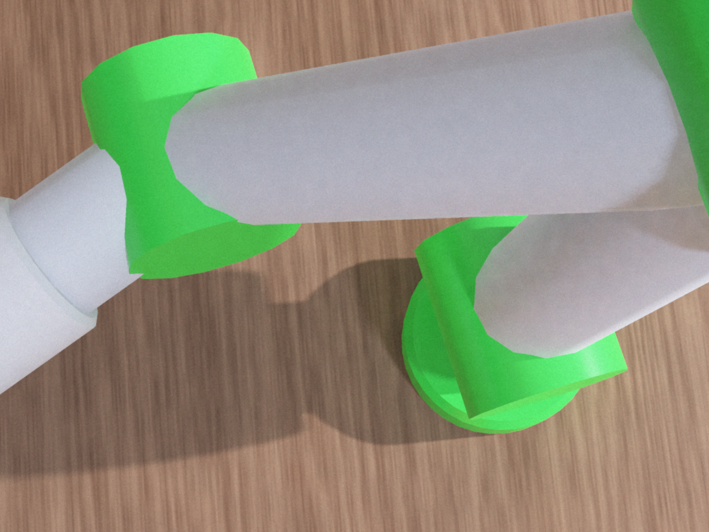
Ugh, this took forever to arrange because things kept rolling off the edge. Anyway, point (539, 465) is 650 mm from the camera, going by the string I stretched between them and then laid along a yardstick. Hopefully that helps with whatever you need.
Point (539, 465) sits 650 mm from the camera.
